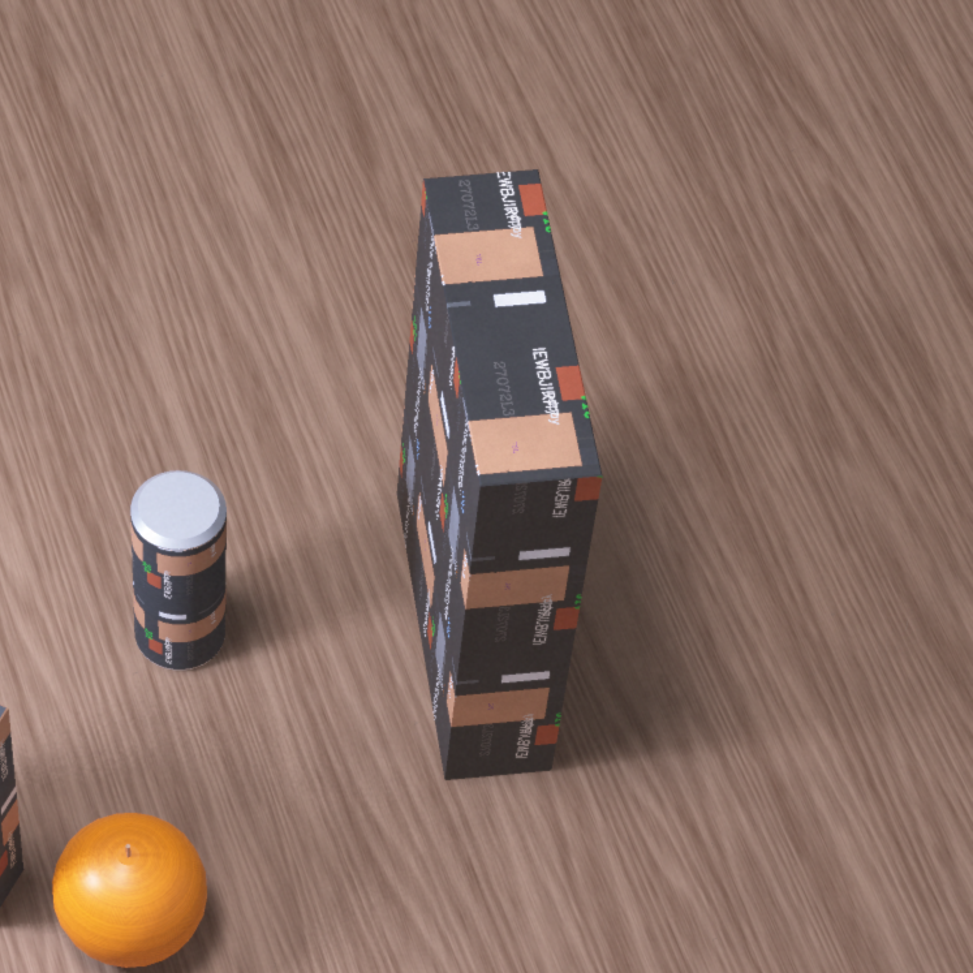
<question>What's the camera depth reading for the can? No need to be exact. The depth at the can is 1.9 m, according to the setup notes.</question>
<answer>1.9 m</answer>
